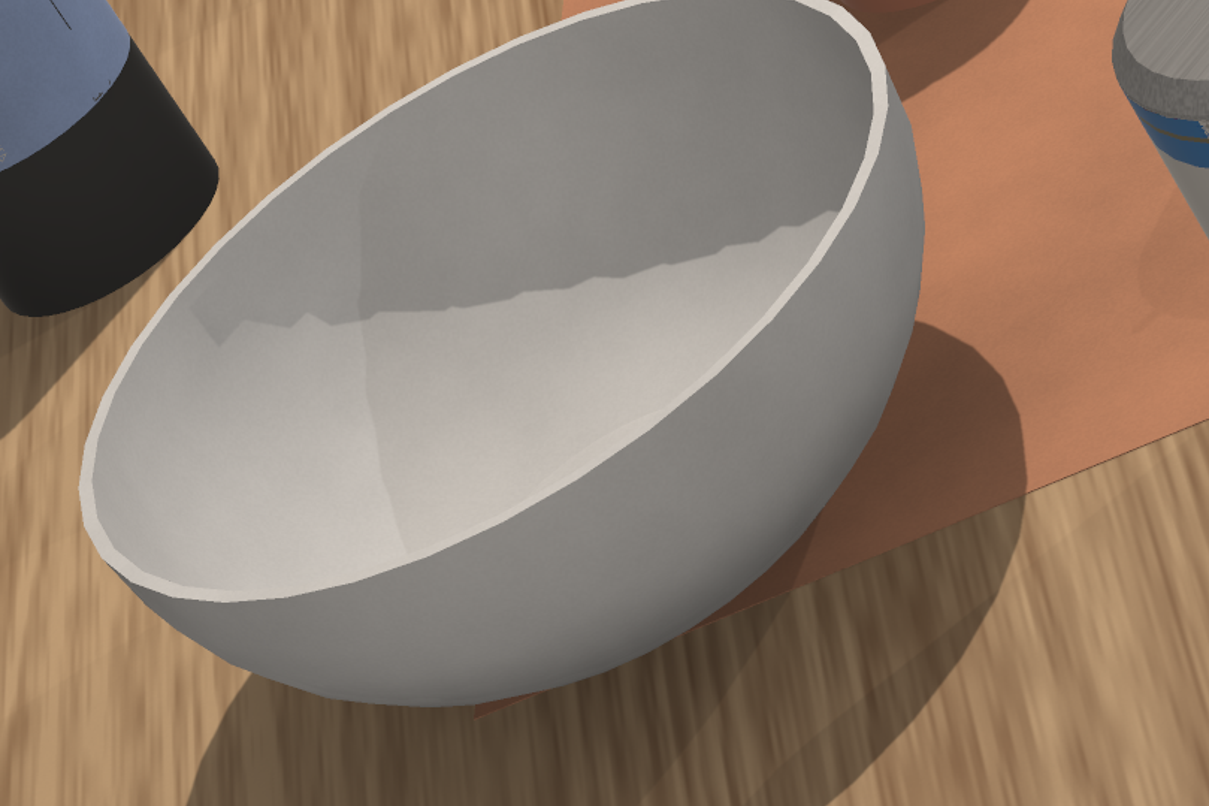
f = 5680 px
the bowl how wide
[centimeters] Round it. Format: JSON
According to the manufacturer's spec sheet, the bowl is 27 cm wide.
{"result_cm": 27}
